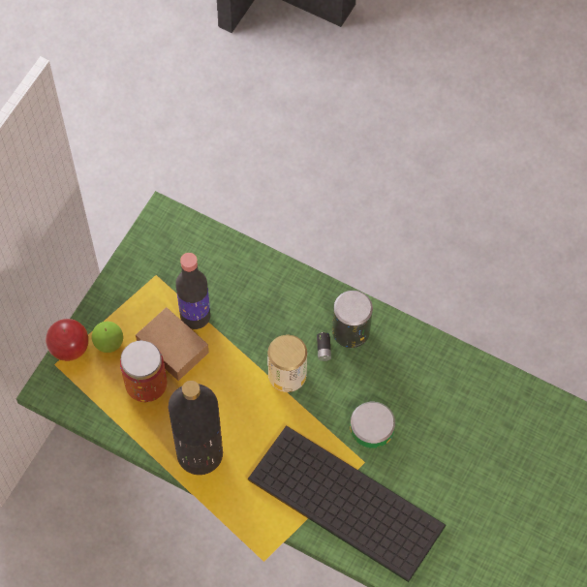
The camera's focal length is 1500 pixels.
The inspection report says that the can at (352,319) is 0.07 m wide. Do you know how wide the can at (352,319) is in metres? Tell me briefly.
0.07 m, as you mentioned.
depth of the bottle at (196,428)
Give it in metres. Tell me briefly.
2.56 m.
